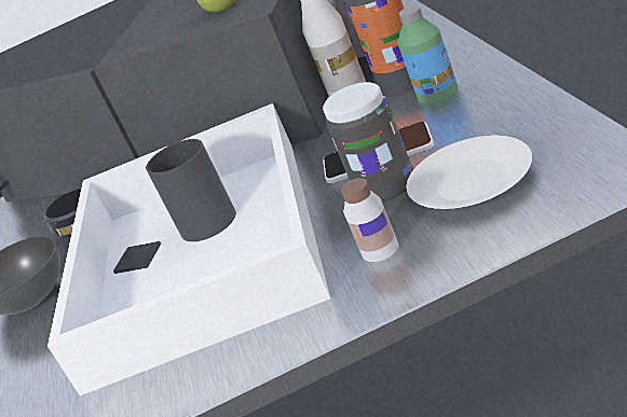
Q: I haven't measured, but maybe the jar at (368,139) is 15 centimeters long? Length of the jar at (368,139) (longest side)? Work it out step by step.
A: Depth ≈ 112.8 cm
Edges: (347, 88), (391, 199)
Size in pixels = √((391 − 347)² + (199 − 88)²) = 119 px
Focal length ≈ 930 px
Actual size = depth × size in pixels / focal length = 112.8 × 119 / 930 = 14.4 cm
